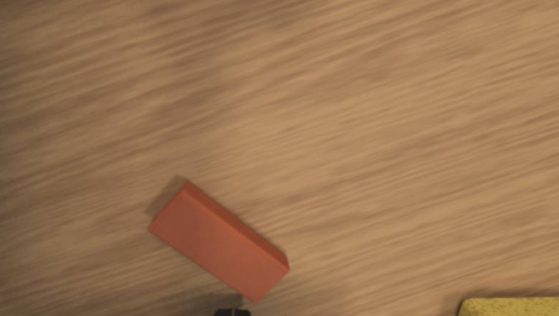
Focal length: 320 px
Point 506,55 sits 4 inches from the camera.
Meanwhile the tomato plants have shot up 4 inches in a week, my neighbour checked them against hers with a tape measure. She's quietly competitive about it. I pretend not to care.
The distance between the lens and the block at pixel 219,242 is 4 inches.
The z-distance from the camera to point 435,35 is 4 inches.
